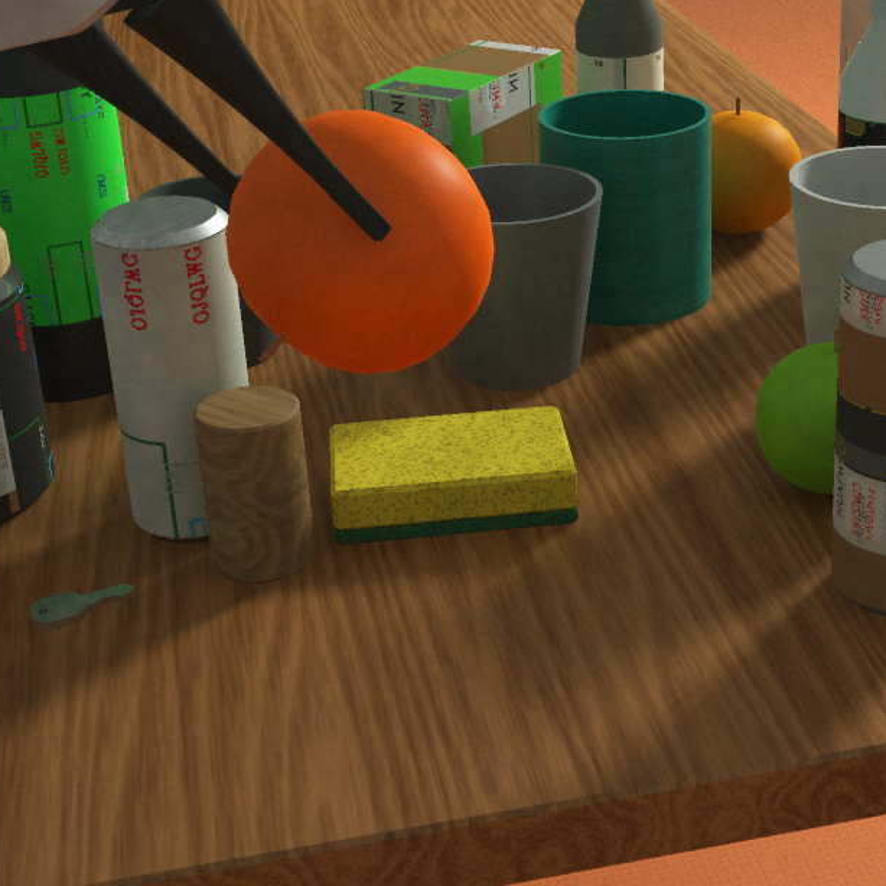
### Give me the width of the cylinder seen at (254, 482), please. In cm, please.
The cylinder seen at (254, 482): about 3.9 cm.

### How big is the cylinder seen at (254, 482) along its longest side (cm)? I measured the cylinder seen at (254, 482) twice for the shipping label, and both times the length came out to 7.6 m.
About 7.6 cm, going by the photo. Is 7.6 m a typo?

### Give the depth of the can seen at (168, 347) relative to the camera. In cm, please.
That's 68.7 cm.

